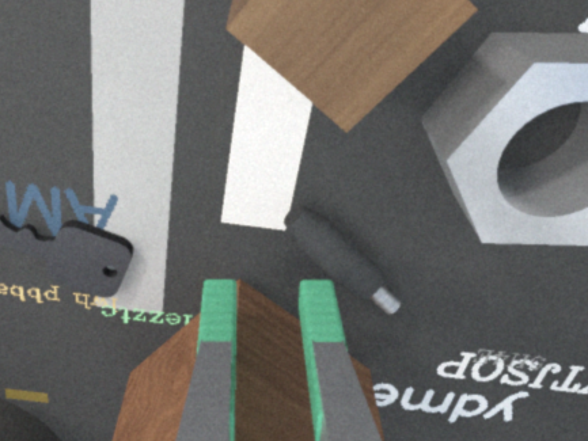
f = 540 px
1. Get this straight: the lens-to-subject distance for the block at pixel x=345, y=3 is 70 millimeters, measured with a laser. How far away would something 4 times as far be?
280 millimeters.
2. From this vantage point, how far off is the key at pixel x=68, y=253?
116 millimeters.
